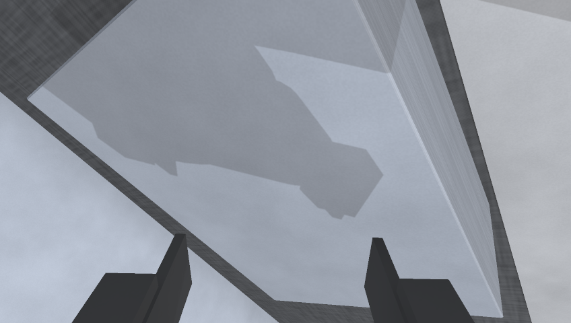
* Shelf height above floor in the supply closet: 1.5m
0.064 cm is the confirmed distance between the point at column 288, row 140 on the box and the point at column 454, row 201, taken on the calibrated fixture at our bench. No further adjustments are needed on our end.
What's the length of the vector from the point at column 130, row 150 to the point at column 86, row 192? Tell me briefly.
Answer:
~0.232m
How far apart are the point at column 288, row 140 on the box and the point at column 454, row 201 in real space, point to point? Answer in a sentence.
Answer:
I think there's been a mix-up: it looks like 0.064m, not 0.064 cm.
